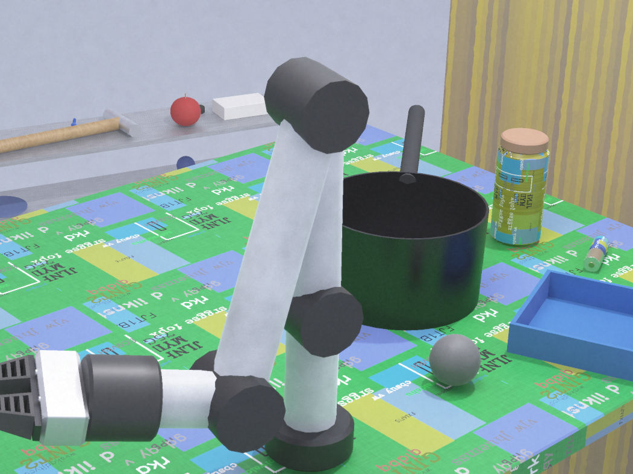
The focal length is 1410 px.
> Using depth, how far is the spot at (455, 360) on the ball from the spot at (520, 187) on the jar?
About 15.1in.
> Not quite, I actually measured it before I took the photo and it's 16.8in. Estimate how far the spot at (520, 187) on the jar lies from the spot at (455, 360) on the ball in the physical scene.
16.8in.
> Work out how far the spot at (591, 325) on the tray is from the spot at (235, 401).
About 25.2in.
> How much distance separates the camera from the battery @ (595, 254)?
About 76.4in.
